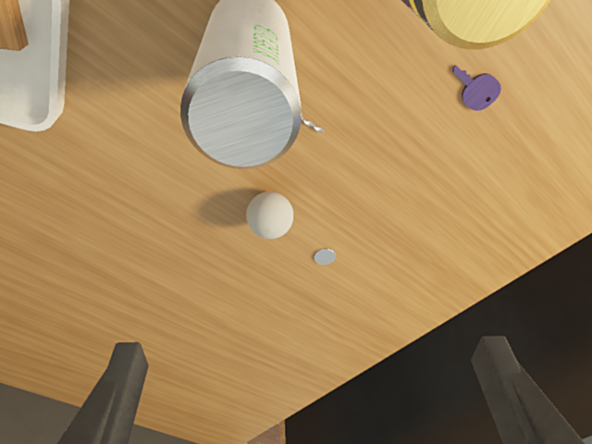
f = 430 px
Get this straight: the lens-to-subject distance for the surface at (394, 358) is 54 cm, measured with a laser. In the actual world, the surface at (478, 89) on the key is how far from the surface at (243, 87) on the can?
Around 16.6 cm.
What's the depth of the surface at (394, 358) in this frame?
54 cm.
